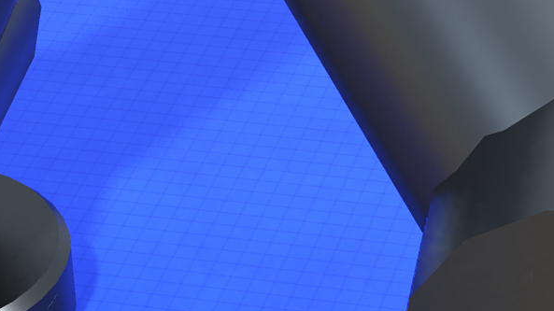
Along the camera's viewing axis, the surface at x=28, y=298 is 1.017 meters out.
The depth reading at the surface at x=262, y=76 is 1.219 meters.
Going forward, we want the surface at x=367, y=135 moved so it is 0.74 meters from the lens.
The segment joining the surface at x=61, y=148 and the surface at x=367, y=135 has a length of 0.423 meters.
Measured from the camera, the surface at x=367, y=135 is 0.766 meters away.
